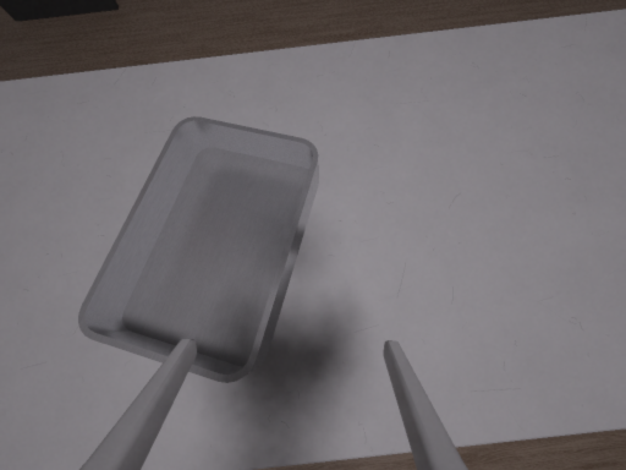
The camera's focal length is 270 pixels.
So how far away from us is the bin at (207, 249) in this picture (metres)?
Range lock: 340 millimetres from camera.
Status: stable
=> 0.34 m
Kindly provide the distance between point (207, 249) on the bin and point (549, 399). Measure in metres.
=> 0.406 m
